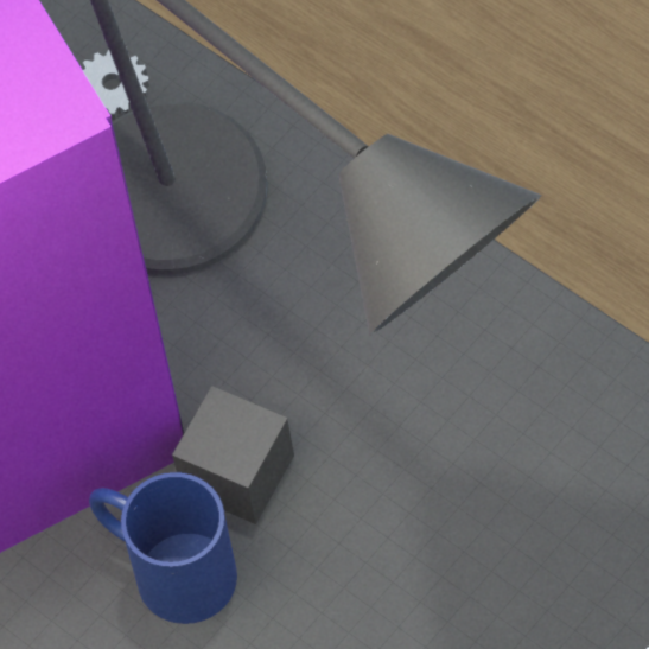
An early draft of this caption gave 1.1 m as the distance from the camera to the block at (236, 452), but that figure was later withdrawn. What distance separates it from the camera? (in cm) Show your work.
Actual span: about 7.4 cm
Endpoints: (189, 427), (280, 478)
Span in pixels = sqrt((280 - 189)^2 + (478 - 427)^2) = 104 px
Focal length: about 4420 px
Depth = focal length * actual span / span in pixels = 4420 * 7.4 / 104 = 314.5 cm
